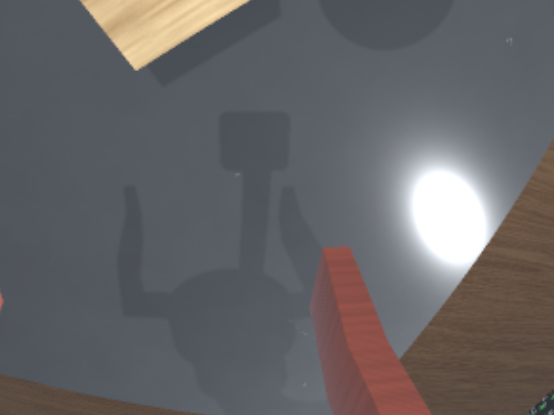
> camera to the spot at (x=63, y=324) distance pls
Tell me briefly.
403mm from the camera.
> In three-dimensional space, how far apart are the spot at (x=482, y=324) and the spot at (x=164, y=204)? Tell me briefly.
Roughly 2040mm in a straight line.
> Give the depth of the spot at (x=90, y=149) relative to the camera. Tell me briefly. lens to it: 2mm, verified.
About 301mm, going by the photo. Is 2mm a typo?
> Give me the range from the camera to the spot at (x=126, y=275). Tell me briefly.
370mm.
